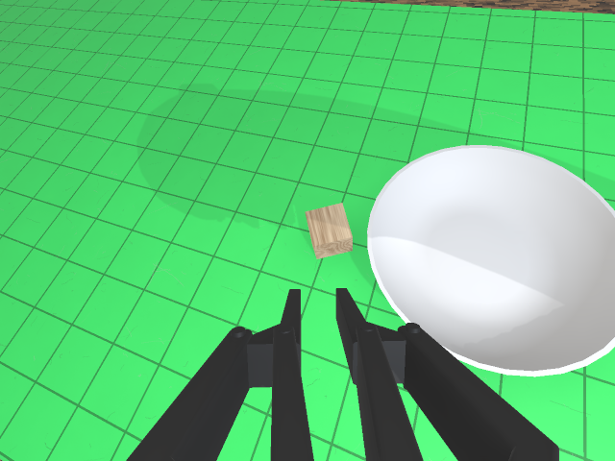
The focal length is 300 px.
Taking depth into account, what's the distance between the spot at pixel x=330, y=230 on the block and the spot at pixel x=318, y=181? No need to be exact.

The straight-line distance between the spot at pixel x=330, y=230 on the block and the spot at pixel x=318, y=181 is 3 inches.

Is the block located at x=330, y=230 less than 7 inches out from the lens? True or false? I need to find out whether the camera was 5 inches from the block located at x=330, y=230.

False

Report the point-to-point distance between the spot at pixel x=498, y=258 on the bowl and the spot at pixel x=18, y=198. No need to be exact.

Going straight from the spot at pixel x=498, y=258 on the bowl to the spot at pixel x=18, y=198 covers 20 inches.

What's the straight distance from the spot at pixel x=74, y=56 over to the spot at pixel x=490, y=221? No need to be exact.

The 3D distance between the spot at pixel x=74, y=56 and the spot at pixel x=490, y=221 comes to 24 inches.

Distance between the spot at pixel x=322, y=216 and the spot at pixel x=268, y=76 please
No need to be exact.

As the crow flies, the spot at pixel x=322, y=216 to the spot at pixel x=268, y=76 is 9 inches.

